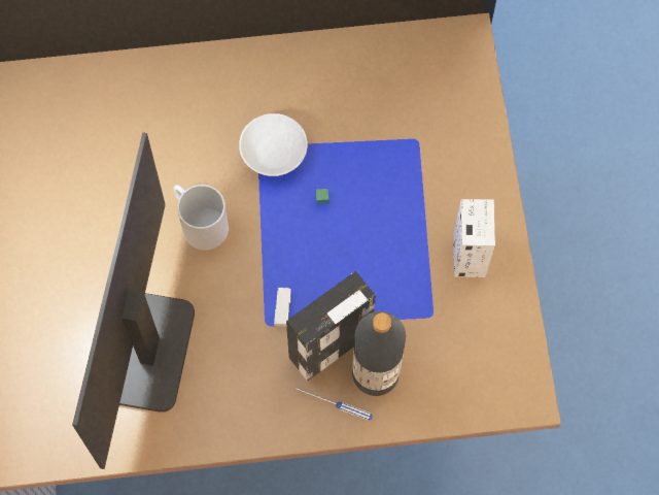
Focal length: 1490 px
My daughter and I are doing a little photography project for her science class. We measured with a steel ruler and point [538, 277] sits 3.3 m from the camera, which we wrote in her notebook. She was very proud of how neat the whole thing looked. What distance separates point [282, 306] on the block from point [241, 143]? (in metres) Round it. about 0.3 m
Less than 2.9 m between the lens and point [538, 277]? no
